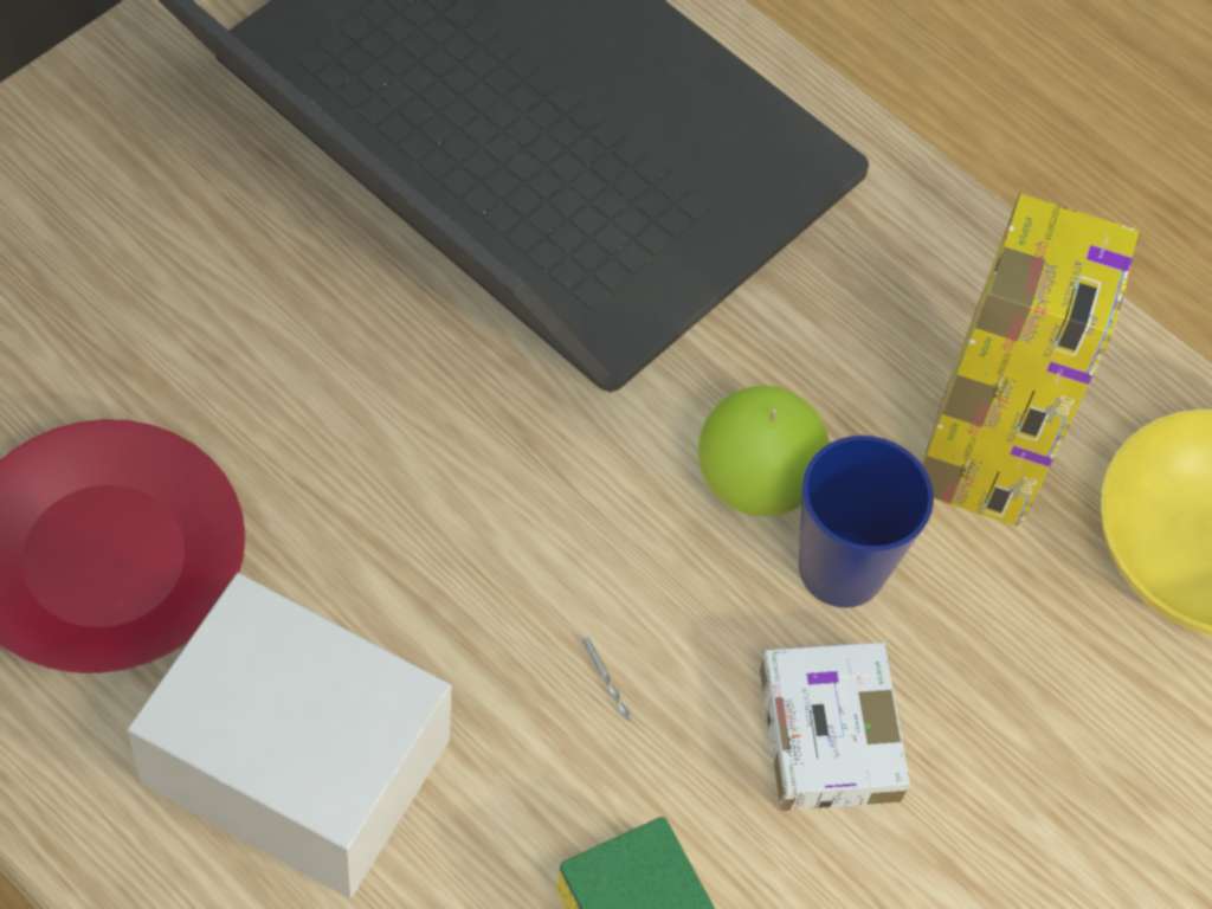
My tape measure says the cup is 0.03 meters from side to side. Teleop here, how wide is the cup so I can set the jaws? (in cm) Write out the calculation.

True span ≈ 3.0 cm, as given
So the width is 3.0 cm.
